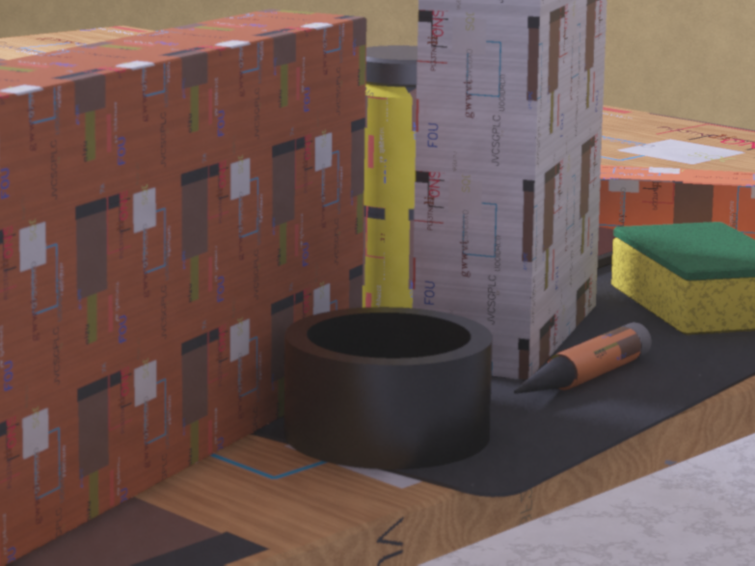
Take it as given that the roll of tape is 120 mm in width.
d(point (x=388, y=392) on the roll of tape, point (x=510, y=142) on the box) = 223 mm.
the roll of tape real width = 120 mm.
